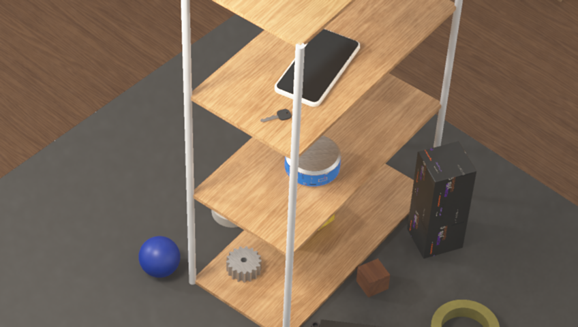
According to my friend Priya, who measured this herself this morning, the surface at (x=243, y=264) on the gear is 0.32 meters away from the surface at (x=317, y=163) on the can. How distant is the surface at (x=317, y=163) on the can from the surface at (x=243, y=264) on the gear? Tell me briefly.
Straight line: 0.32 meters.

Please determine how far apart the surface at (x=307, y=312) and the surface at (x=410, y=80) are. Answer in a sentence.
It comes to 2.25 meters.

